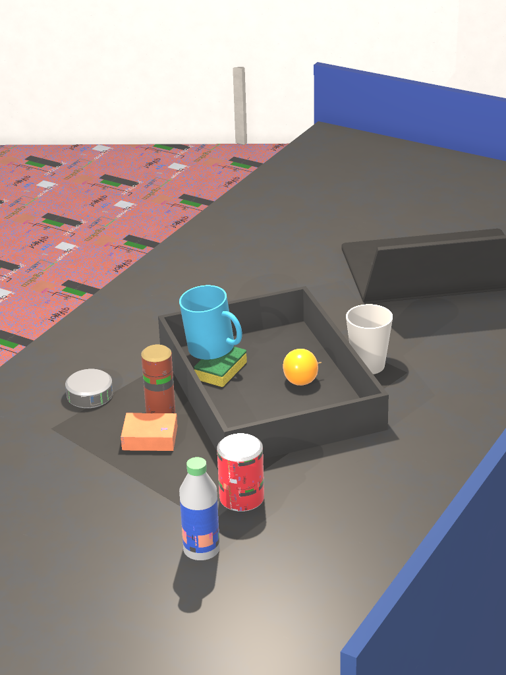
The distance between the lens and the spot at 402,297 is 2.93 metres.
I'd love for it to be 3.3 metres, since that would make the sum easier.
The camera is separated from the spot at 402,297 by 2.93 metres.
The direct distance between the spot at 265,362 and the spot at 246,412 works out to 0.17 metres.
